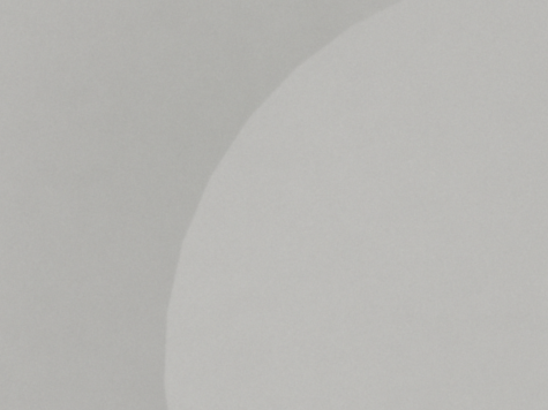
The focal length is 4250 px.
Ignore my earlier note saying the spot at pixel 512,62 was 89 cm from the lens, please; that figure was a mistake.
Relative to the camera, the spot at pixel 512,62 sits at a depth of 53 cm.
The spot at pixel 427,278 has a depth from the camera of 52 cm.
